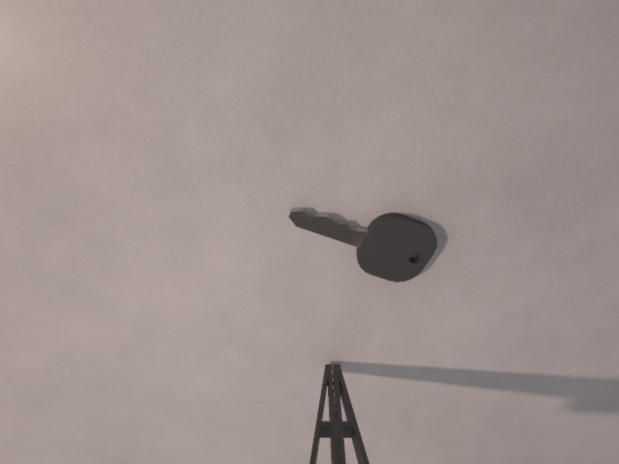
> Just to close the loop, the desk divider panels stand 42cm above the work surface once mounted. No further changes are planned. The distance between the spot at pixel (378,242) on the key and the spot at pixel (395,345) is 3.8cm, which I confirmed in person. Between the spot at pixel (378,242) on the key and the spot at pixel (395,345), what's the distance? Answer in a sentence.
The spot at pixel (378,242) on the key and the spot at pixel (395,345) are 3.8cm apart.
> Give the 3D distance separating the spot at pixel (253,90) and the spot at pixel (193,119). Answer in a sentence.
Between the spot at pixel (253,90) and the spot at pixel (193,119), the distance is 1.3cm.
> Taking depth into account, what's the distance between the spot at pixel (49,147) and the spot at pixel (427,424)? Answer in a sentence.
Measured point to point, the spot at pixel (49,147) and the spot at pixel (427,424) are 13.5cm apart.
